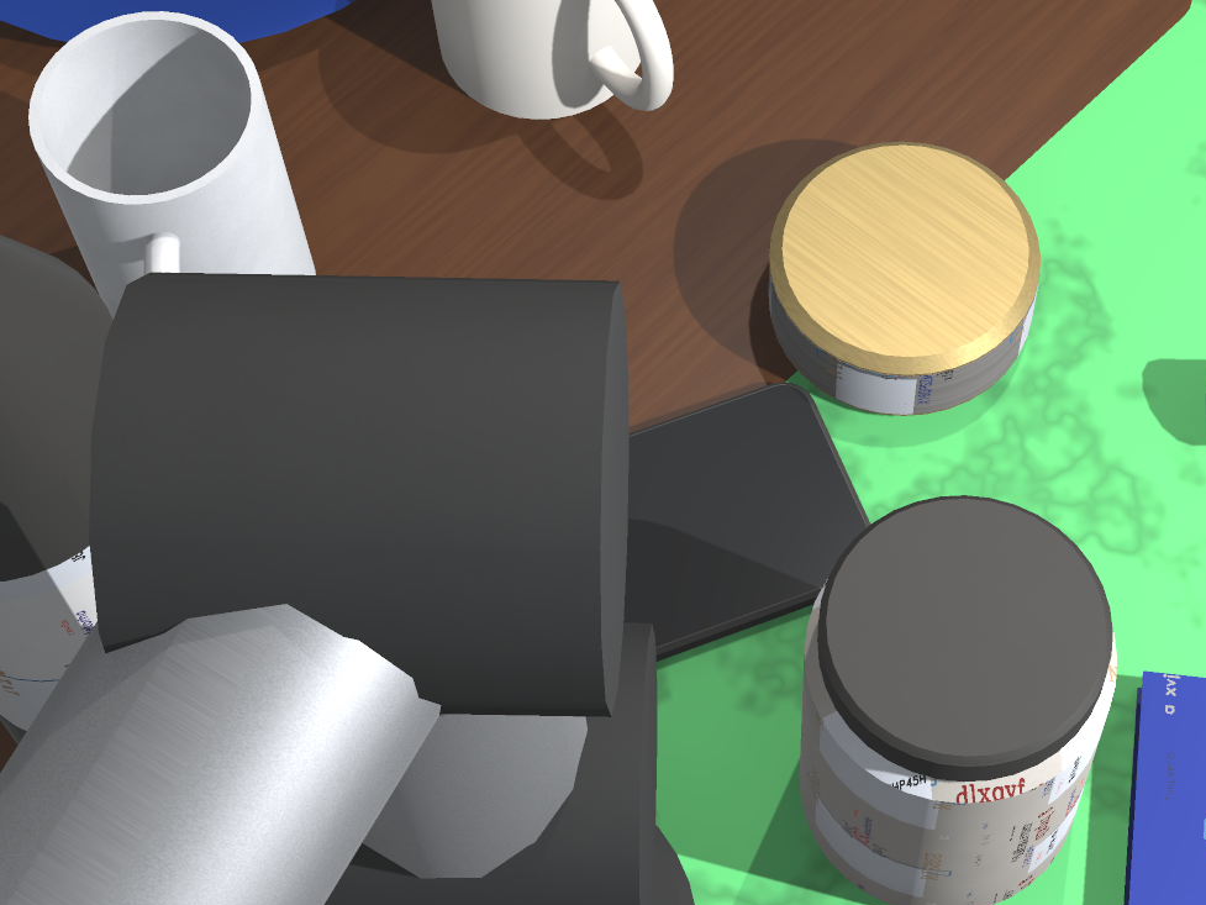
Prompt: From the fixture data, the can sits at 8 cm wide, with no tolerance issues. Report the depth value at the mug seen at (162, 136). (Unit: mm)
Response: 792 mm

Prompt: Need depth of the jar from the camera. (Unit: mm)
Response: 640 mm

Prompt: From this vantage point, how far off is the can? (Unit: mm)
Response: 788 mm

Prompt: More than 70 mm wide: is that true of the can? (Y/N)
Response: Y

